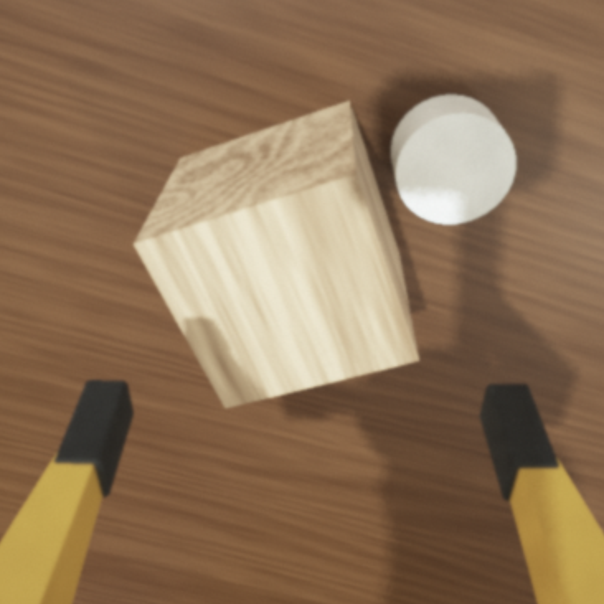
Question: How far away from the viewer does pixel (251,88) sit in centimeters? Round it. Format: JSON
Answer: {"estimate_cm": 20}

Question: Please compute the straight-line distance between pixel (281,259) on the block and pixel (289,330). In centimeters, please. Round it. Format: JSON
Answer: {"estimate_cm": 2}

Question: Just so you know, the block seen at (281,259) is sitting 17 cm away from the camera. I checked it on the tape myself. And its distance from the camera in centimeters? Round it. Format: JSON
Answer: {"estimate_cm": 17}

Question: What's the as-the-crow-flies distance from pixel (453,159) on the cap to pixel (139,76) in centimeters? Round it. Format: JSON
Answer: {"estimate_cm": 11}

